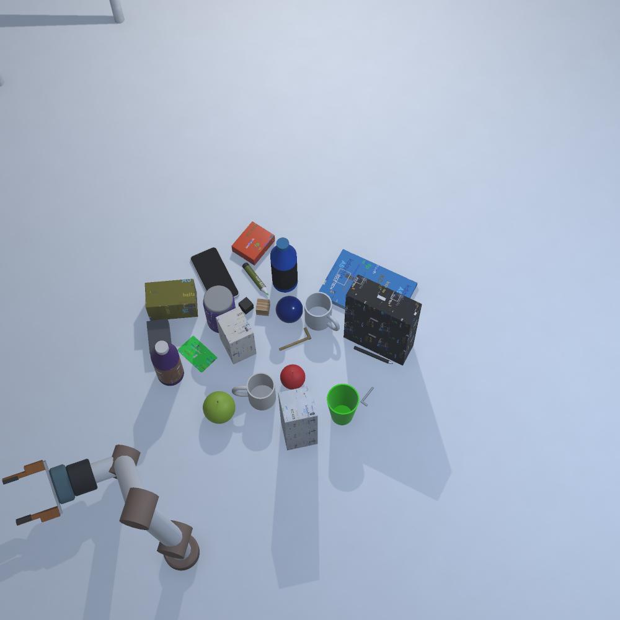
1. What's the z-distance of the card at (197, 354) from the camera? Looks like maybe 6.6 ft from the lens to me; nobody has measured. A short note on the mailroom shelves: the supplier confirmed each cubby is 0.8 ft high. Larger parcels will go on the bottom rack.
Maybe 8.5 ft.
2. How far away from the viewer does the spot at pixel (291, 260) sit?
8.3 ft or so.
